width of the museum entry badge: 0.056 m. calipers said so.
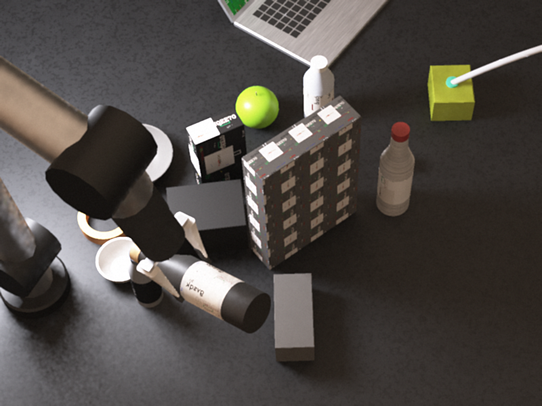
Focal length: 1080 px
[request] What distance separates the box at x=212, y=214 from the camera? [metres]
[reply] 1.9 m or so.
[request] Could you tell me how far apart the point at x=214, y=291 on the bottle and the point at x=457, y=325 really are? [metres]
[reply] I get 0.6 m.
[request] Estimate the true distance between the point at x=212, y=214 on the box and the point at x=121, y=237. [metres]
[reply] Around 0.2 m, point to point.
